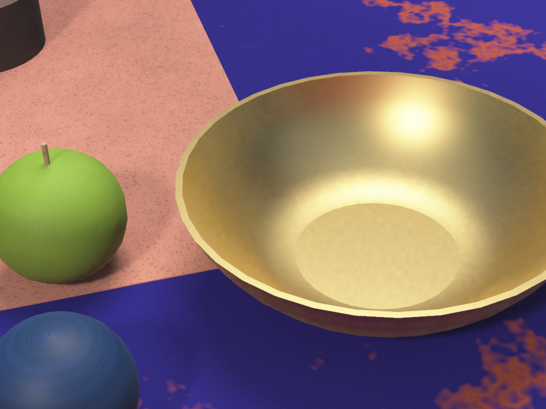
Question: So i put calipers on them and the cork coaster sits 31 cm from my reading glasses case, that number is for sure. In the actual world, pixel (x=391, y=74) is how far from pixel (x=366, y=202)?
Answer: ~6.5 cm

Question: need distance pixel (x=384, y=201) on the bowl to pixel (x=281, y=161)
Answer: ~5.3 cm

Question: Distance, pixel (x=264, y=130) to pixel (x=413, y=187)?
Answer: ~7.7 cm

